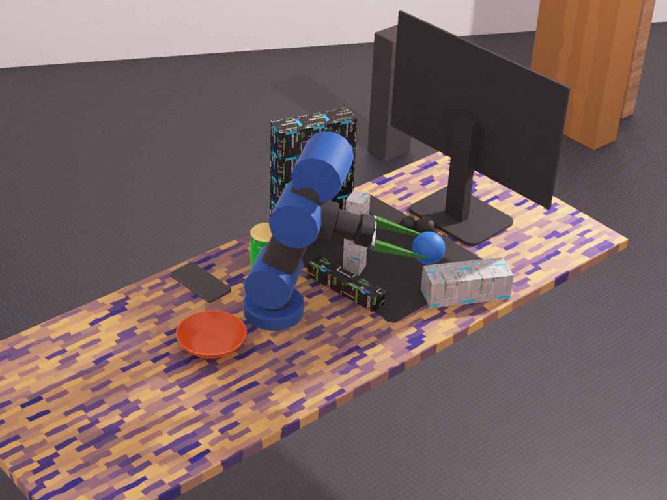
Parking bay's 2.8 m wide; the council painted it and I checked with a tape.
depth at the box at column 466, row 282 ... 2.7 m
